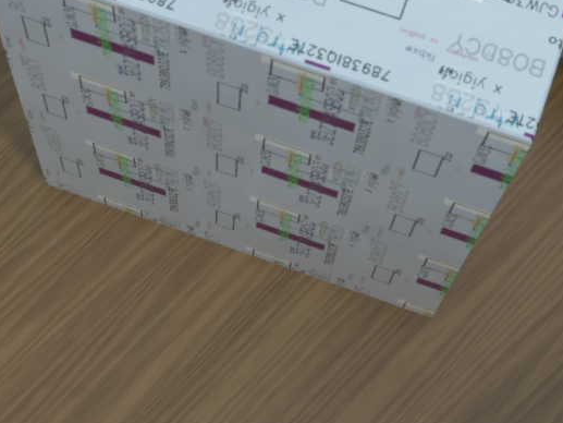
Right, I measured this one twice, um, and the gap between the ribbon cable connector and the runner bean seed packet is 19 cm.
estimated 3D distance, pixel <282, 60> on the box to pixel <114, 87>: 8 cm
